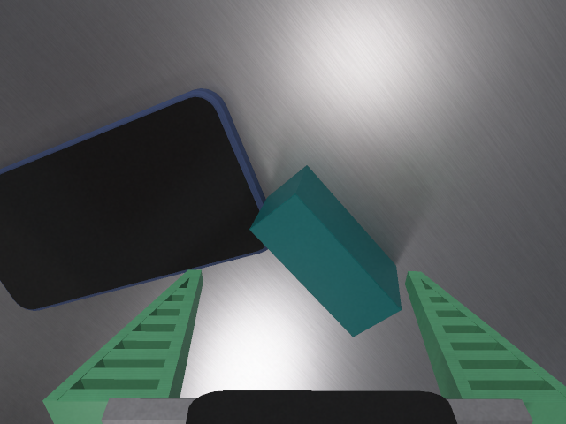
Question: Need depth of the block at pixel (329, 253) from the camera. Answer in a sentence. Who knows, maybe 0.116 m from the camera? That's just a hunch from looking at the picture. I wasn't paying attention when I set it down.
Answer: The scene depth at the block at pixel (329, 253) is 0.142 m.

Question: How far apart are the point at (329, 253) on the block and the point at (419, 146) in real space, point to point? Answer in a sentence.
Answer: The segment joining the point at (329, 253) on the block and the point at (419, 146) has a length of 0.051 m.

